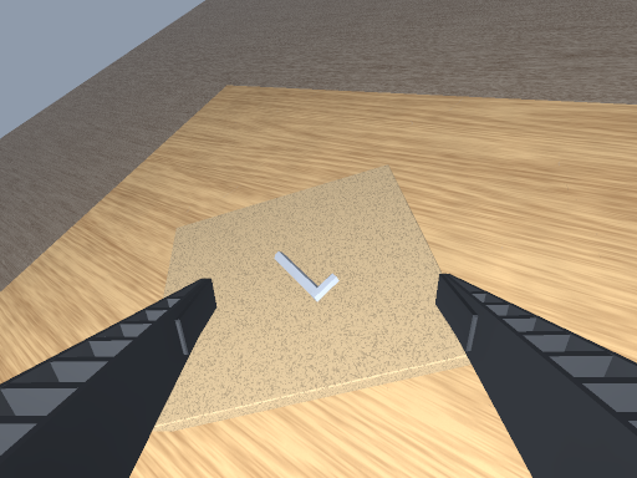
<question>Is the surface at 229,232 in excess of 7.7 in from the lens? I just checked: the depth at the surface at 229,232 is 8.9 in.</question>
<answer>Yep.</answer>
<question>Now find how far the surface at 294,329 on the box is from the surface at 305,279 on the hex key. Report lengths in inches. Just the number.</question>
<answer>1.2</answer>
